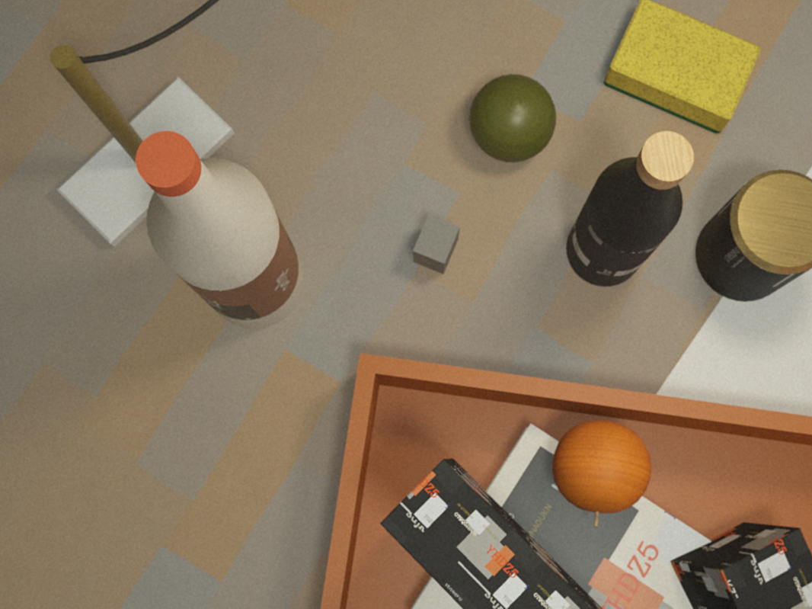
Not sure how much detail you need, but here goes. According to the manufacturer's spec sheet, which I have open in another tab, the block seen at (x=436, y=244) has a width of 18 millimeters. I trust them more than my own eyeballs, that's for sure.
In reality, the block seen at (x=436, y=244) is 18 millimeters wide.
